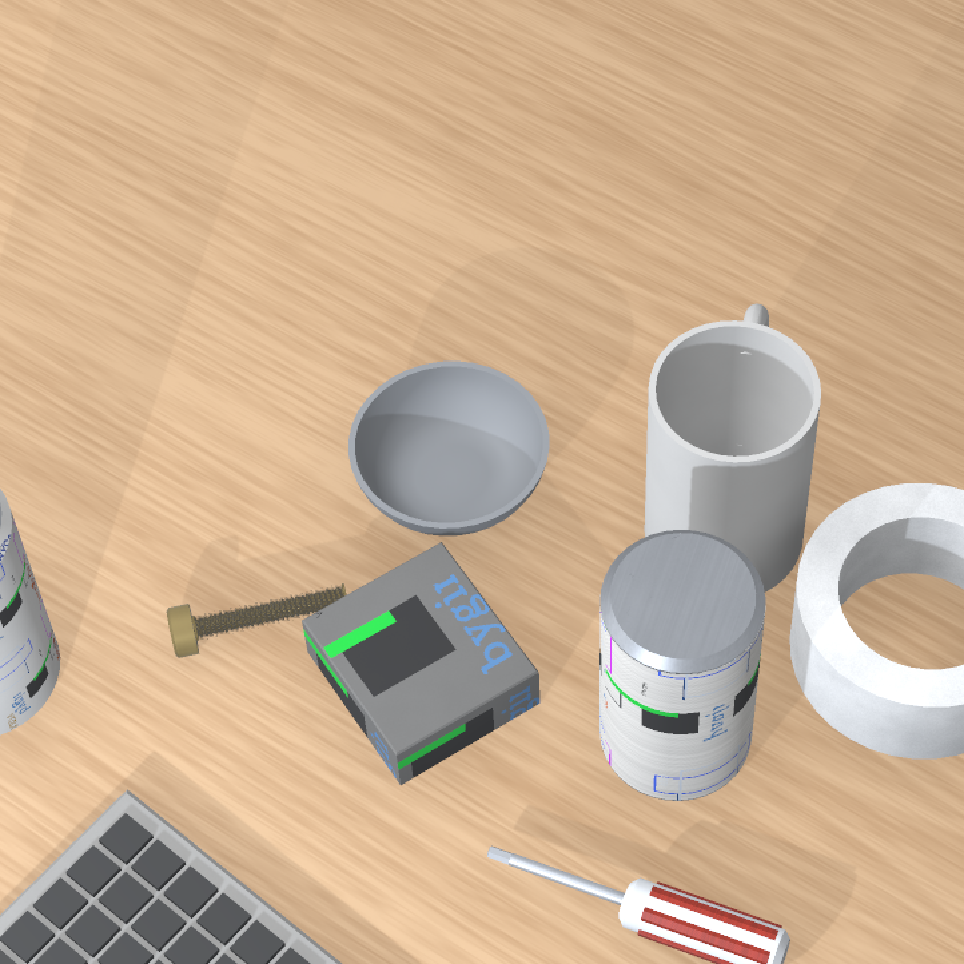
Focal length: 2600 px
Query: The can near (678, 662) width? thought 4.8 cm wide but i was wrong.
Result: My estimate is 6.4 cm.
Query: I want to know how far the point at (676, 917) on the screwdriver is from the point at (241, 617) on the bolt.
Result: The distance is about 23.9 cm.
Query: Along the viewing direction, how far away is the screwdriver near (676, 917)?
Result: Around 106.6 cm.
